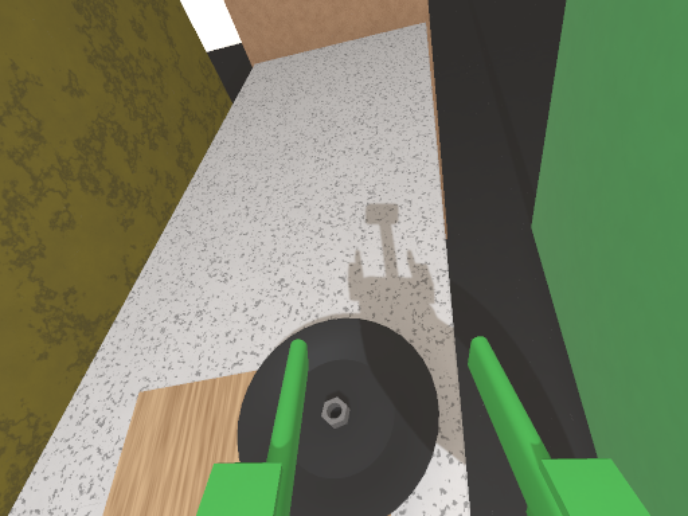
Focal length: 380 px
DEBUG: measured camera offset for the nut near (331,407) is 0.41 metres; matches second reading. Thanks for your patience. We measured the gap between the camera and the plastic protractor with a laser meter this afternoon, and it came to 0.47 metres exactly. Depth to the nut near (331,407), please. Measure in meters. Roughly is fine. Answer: 0.41 metres
